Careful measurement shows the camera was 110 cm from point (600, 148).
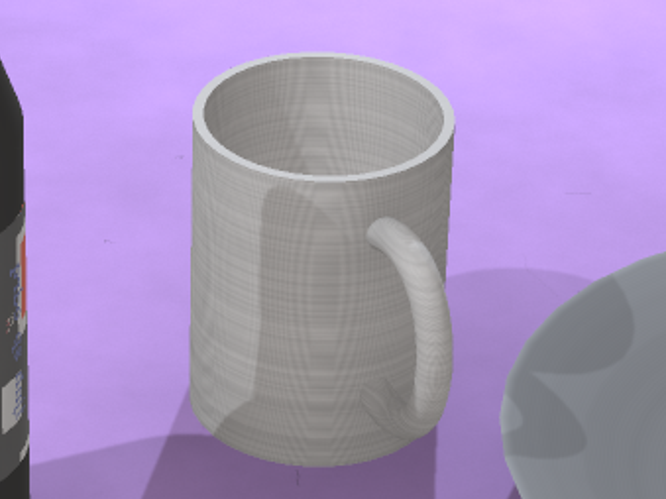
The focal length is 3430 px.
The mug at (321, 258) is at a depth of 91 cm.
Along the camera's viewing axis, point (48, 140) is 109 cm out.
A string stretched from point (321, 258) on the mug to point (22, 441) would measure 10 cm.
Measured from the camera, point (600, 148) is 110 cm away.
